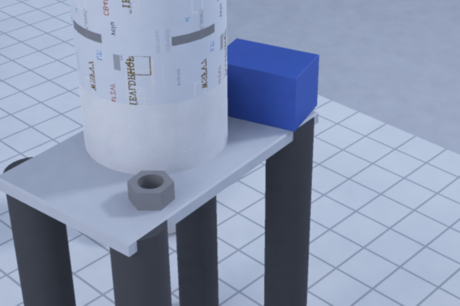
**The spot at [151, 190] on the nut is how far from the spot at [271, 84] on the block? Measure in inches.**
3.8 in

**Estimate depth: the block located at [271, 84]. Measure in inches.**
18.7 in

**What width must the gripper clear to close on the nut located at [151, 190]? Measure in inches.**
0.9 in

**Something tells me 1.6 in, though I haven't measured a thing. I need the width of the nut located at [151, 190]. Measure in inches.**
0.9 in

